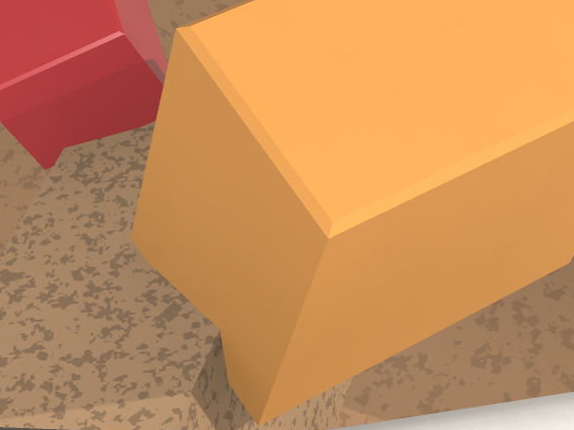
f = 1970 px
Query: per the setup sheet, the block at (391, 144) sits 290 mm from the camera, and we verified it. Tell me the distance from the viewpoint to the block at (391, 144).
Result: 290 mm from the camera.
